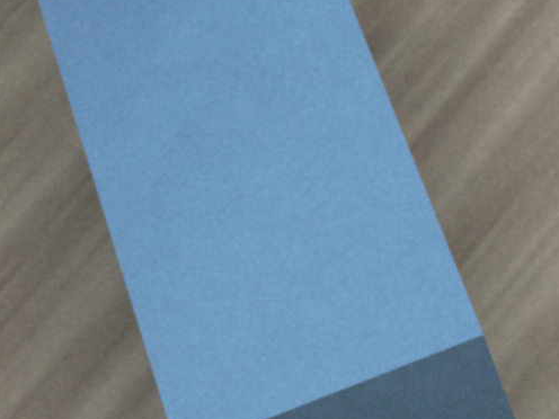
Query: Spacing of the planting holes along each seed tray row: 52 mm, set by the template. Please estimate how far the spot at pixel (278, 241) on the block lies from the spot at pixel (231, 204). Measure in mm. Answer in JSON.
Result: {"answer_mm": 9}
